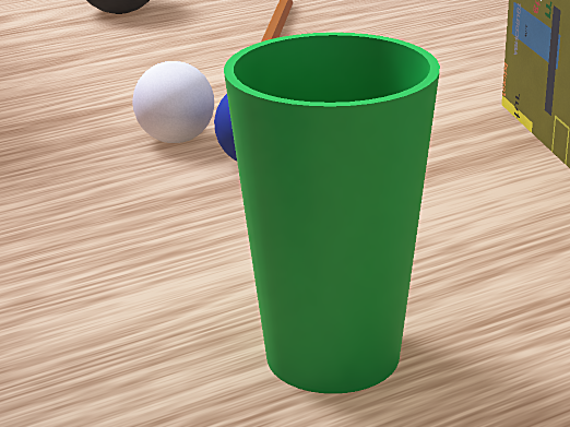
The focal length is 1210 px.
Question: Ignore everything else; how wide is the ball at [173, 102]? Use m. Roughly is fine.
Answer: 0.04m.

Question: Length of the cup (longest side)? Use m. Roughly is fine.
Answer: 0.12m.

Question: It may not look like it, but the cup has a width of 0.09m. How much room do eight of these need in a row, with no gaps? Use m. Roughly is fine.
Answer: 0.72m.

